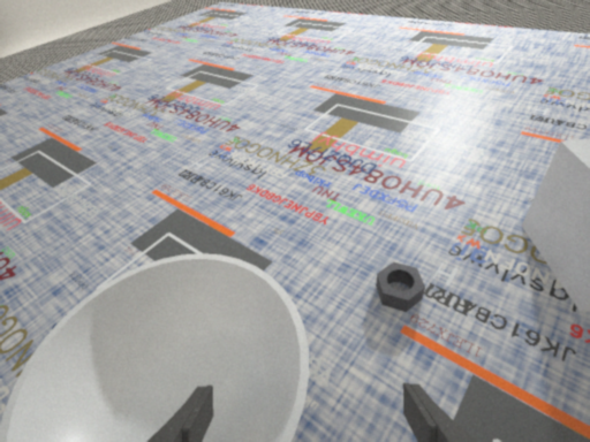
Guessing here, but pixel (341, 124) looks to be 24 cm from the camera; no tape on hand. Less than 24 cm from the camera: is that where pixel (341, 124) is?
No.
